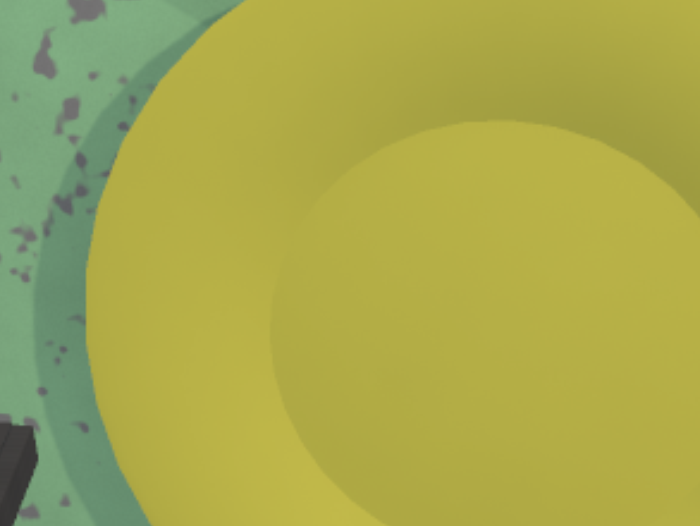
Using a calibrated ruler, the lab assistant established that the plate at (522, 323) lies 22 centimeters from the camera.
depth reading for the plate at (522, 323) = 22 centimeters
